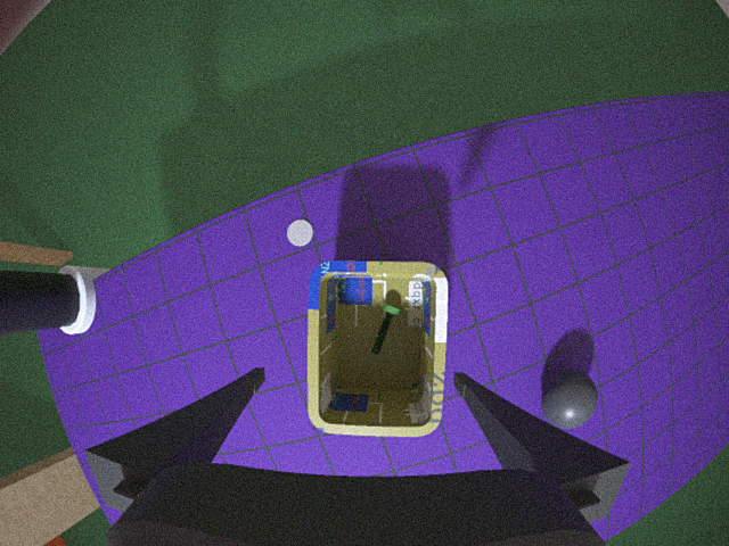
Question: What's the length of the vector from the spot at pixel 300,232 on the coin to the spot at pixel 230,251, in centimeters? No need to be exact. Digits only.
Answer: 8

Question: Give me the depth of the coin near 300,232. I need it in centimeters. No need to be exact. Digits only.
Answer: 31

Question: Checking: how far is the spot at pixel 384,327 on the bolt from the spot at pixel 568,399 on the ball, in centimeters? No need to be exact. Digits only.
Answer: 18

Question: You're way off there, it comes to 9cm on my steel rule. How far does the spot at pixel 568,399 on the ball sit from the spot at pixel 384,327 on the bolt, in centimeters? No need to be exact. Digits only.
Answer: 9

